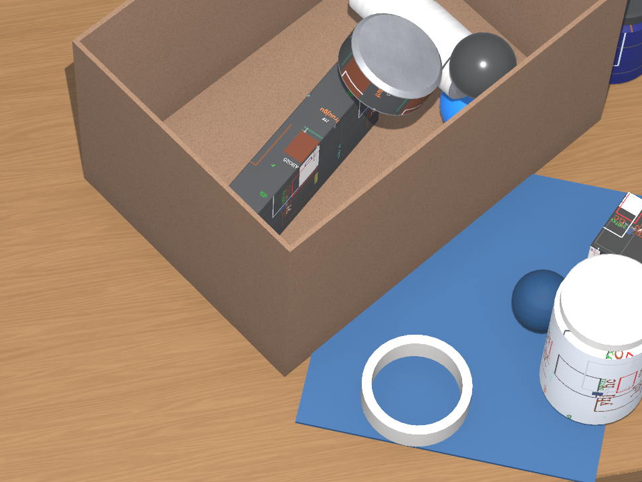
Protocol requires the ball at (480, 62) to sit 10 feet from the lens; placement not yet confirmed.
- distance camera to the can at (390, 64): 8 feet
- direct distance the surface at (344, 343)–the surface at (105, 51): 1 foot
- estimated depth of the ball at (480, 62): 8 feet
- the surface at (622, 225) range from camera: 8 feet
